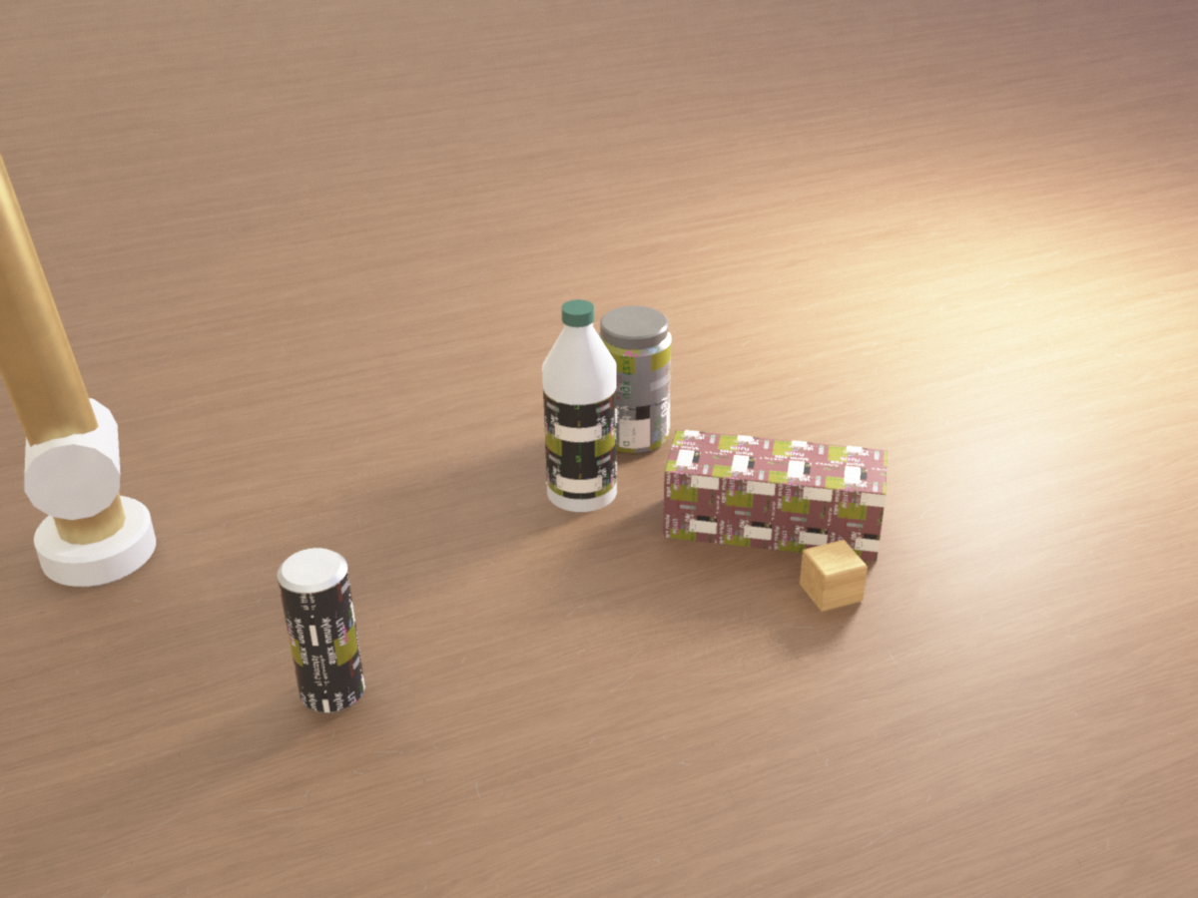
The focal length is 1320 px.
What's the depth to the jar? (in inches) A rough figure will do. 52
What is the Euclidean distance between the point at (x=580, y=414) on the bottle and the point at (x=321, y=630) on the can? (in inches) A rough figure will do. 13
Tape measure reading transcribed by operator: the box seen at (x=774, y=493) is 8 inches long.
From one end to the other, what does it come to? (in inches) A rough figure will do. 8
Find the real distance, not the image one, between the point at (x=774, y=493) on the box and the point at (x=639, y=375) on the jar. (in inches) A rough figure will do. 8
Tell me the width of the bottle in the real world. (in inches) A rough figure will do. 3
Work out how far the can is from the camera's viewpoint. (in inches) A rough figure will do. 41
